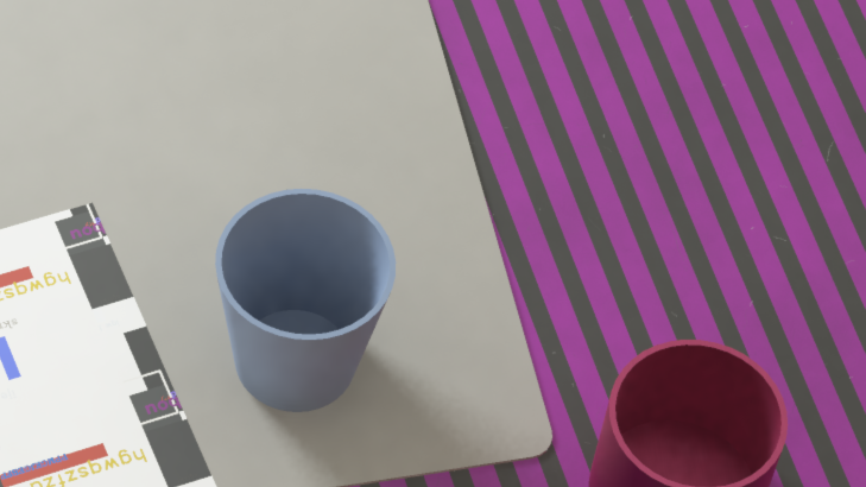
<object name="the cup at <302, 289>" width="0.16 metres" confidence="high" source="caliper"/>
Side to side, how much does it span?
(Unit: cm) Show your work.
Physical size: about 16.0 cm, as given
Answer: 16.0 cm
